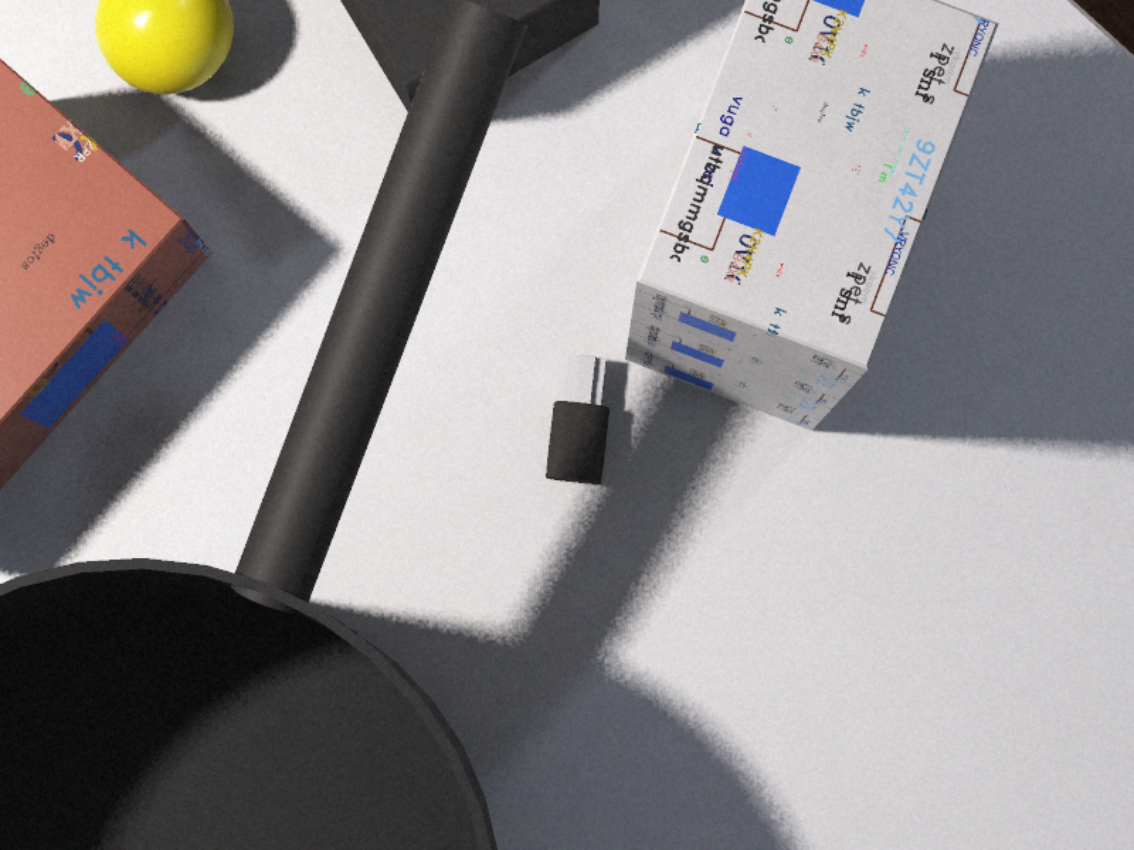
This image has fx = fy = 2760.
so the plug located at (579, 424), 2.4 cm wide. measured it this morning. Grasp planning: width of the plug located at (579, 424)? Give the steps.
Actual size: about 2.4 cm (given)
So the width is 2.4 cm.
